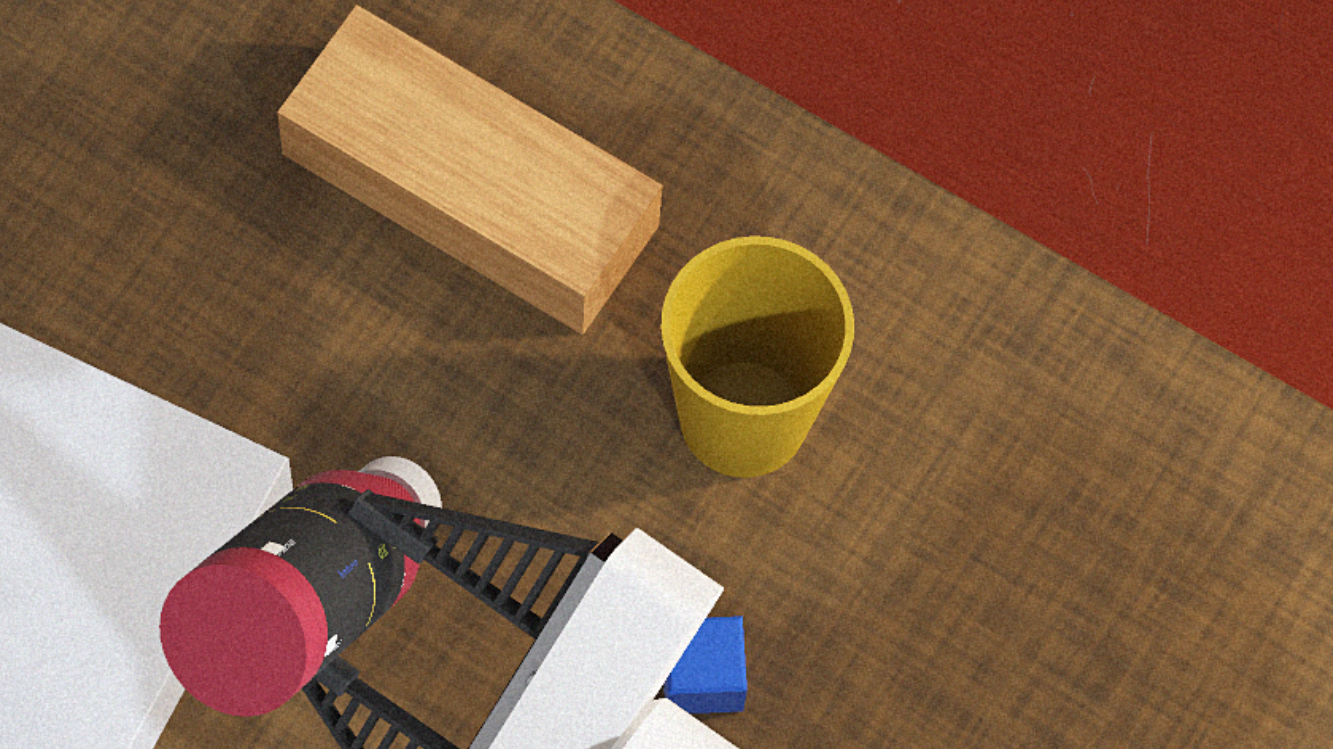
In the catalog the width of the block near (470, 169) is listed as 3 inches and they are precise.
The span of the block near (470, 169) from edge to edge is 3 inches.
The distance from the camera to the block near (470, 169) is 73.1 inches.
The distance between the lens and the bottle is 57.9 inches.
